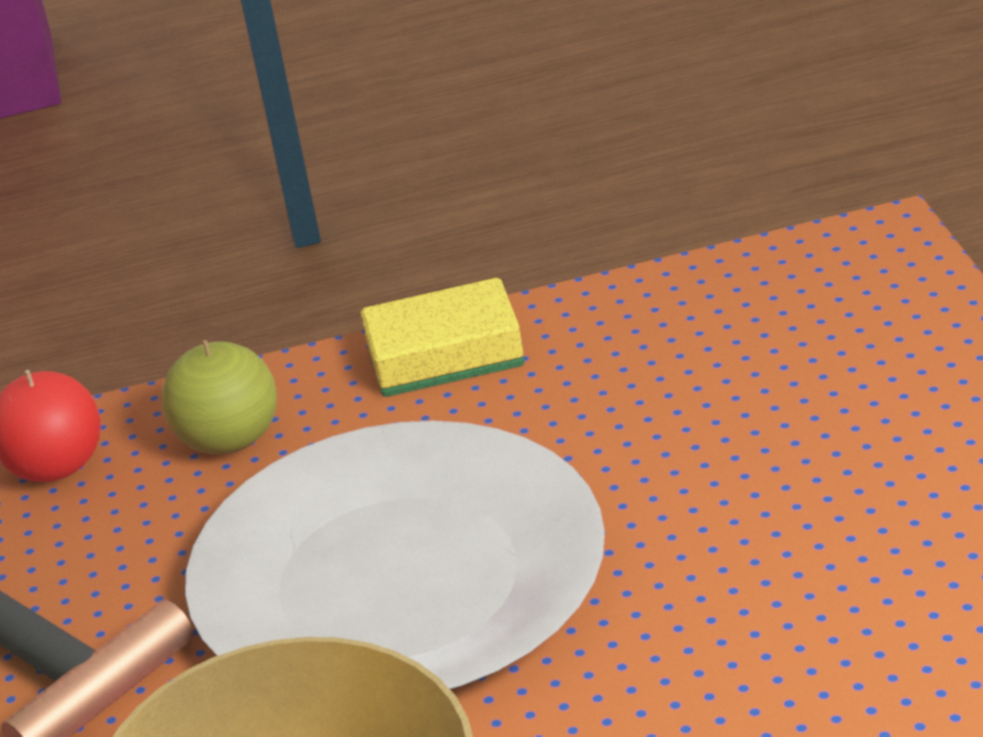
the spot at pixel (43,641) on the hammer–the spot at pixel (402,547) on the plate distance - 20 centimetres.
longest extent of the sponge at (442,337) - 8.9 centimetres.
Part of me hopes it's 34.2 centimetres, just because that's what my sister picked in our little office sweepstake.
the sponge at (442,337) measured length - 8.9 centimetres.
